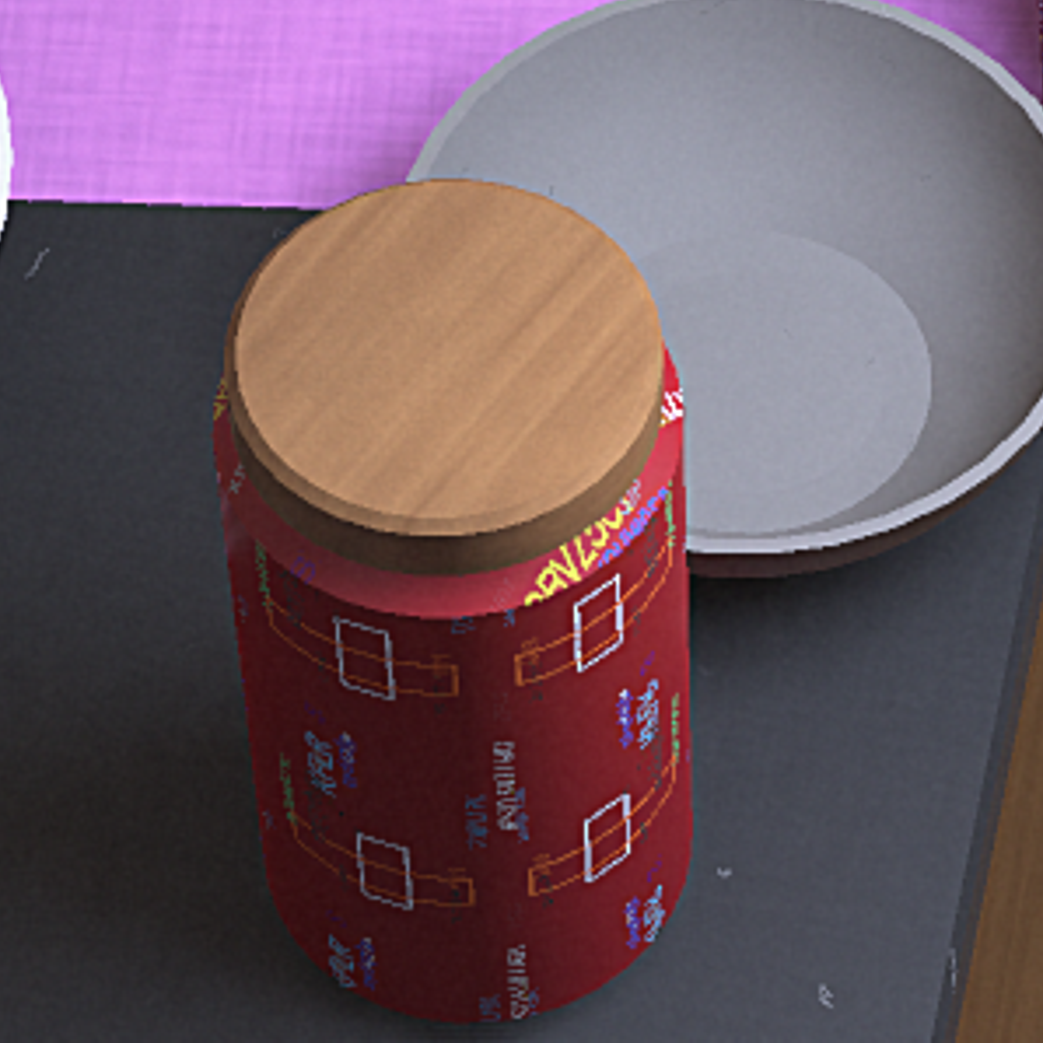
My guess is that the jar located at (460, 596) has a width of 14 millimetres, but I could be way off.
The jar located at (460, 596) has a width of 72 millimetres.
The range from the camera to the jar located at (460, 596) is 1016 millimetres.
